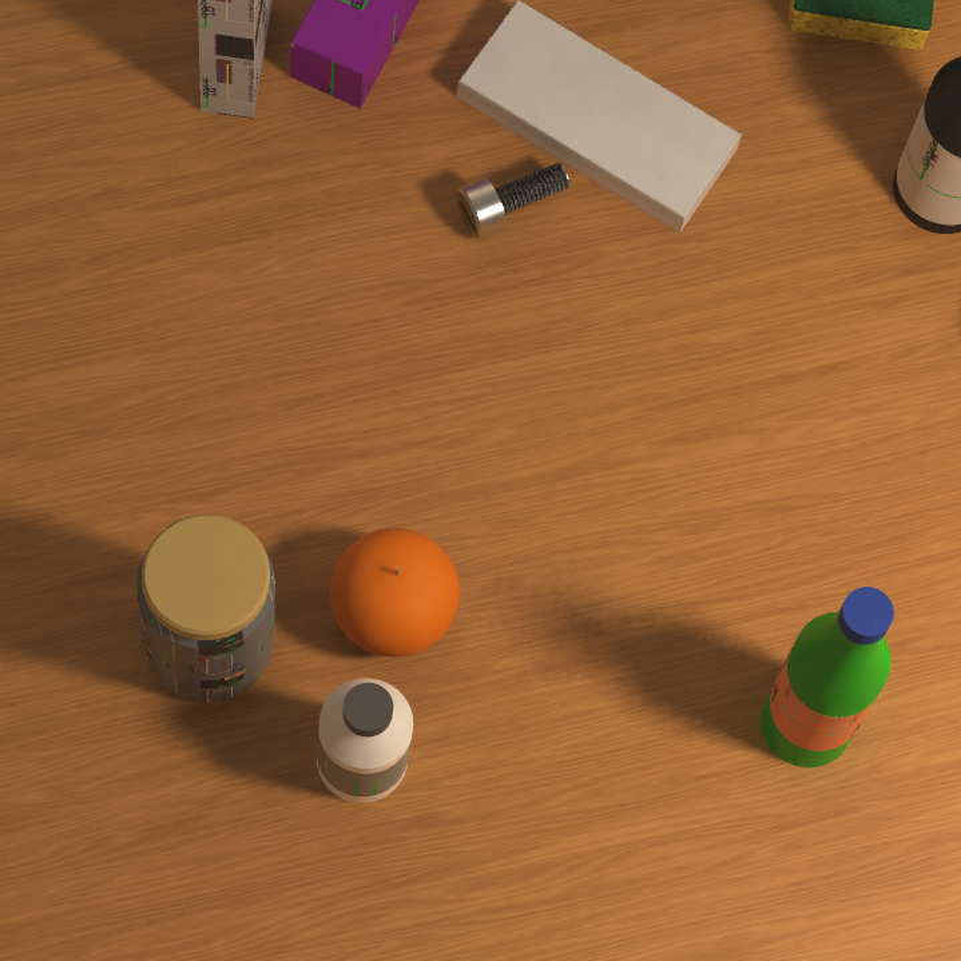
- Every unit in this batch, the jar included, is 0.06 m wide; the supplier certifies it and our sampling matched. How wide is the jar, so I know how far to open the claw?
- 0.06 m
